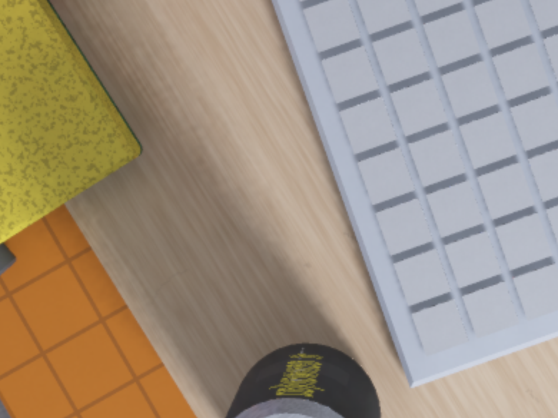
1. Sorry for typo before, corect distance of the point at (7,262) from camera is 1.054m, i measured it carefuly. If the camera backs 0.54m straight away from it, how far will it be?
That would be 1.594m.
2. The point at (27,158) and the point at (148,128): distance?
It comes to 0.056m.
